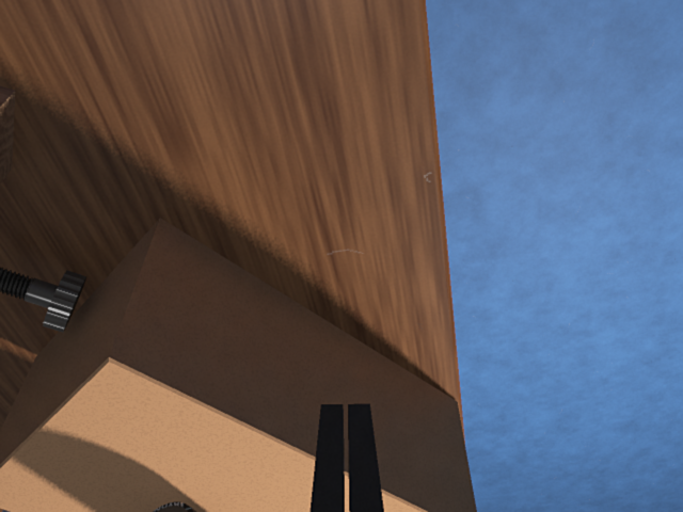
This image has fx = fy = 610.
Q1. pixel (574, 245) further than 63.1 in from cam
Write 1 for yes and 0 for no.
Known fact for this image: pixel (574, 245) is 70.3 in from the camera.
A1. 1

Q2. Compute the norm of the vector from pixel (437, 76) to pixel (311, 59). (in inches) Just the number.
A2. 49.2

